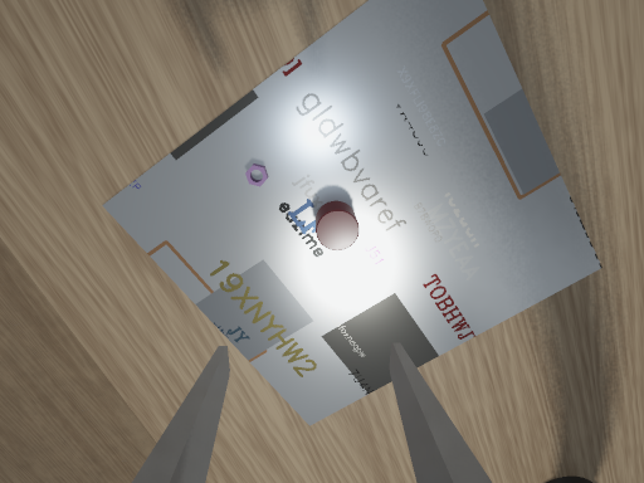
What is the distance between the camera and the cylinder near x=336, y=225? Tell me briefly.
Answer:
I'd say 30.3cm.
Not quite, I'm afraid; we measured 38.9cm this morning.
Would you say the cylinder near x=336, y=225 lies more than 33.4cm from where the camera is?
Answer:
yes
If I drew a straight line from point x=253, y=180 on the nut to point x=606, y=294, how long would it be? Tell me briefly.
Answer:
45.6cm
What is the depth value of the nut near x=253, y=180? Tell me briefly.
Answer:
39.8cm.
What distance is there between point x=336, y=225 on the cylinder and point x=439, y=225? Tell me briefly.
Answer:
It comes to 12.7cm.
